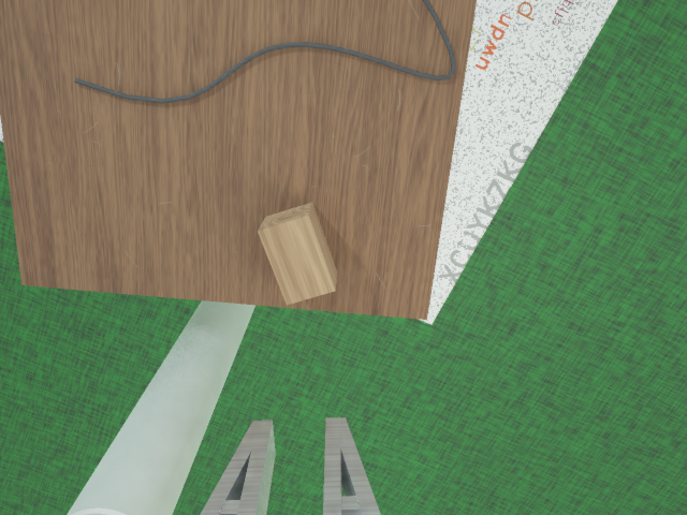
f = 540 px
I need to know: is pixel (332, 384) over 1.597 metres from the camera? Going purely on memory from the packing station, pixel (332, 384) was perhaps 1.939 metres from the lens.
no
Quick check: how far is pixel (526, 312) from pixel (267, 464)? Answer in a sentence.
They're about 1.131 metres apart.
